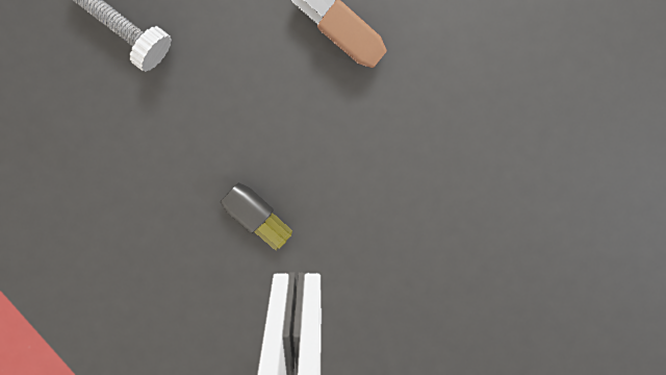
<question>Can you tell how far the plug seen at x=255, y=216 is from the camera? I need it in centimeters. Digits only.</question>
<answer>19</answer>
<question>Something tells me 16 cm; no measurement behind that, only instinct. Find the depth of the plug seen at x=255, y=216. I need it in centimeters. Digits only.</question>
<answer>19</answer>
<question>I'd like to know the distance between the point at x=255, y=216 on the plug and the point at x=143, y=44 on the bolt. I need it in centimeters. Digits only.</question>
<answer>9</answer>
